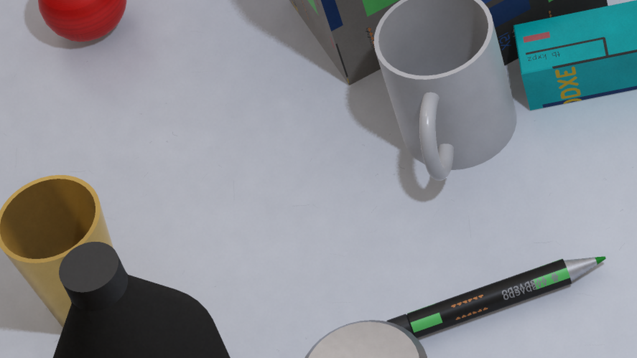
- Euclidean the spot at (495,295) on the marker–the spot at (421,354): 14 cm.
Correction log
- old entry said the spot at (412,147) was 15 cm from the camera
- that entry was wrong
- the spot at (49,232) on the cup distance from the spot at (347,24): 24 cm.
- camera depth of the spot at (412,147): 157 cm.
